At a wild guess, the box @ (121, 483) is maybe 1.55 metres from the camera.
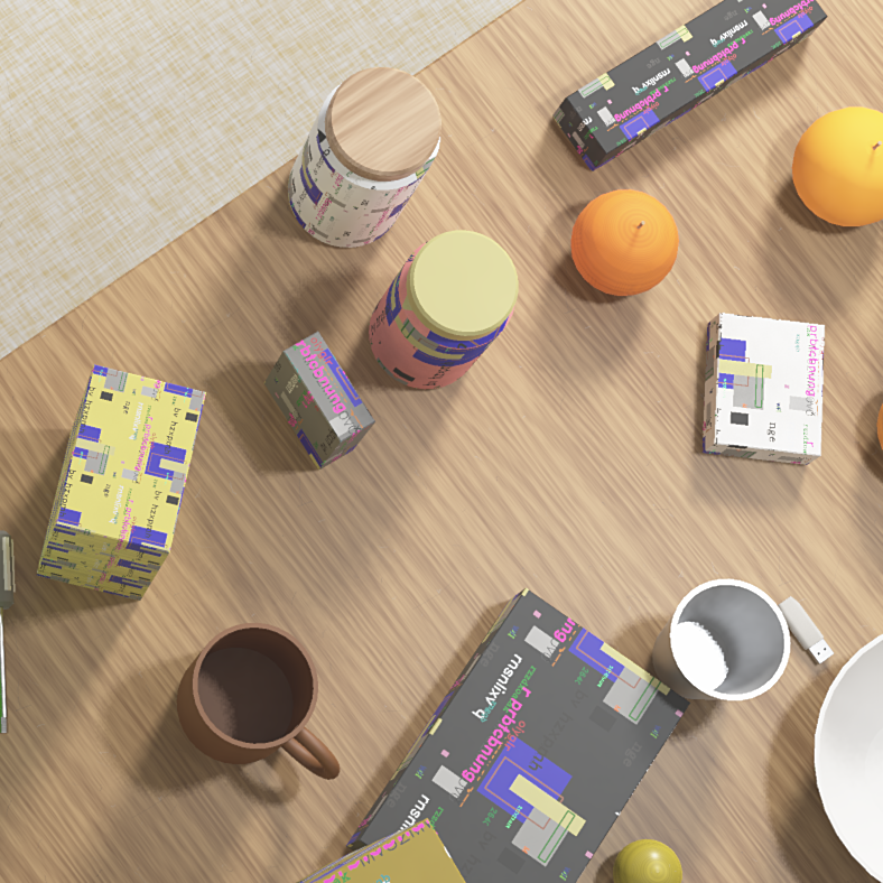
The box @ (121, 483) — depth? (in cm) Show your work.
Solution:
True span: about 7.1 cm
Edge pixels: (61, 469), (180, 497)
Span in the image = sqrt((180 - 61)^2 + (497 - 469)^2) = 122 px
Focal length: about 2650 px
Distance = focal length * true span / span in the image = 2650 * 7.1 / 122 = 154.2 cm
